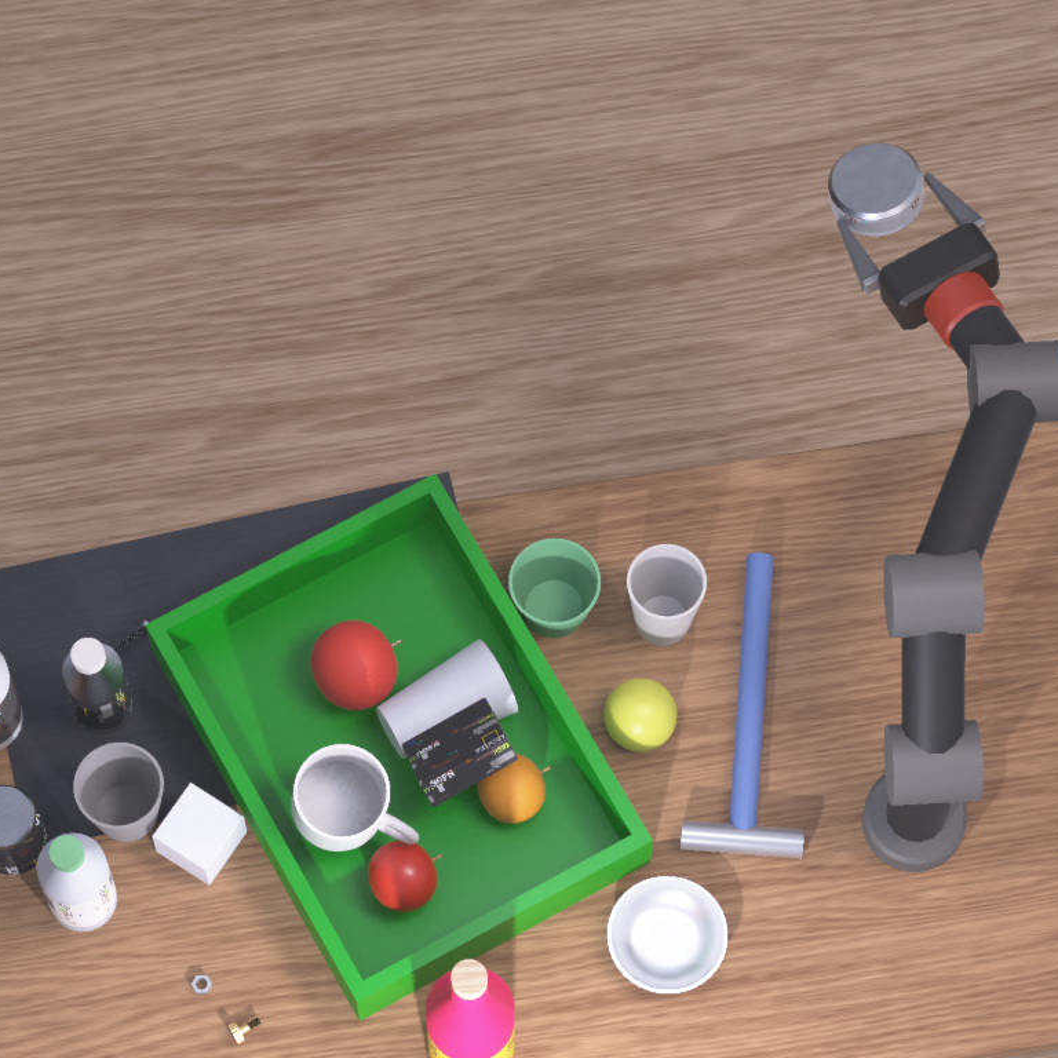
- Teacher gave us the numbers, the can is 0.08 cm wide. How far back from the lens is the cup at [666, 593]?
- 3.9 meters
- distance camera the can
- 3.79 meters
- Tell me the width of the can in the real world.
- About 0.08 meters, going by the photo. Is 0.08 cm a typo?
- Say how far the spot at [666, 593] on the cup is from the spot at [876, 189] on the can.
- 0.42 meters
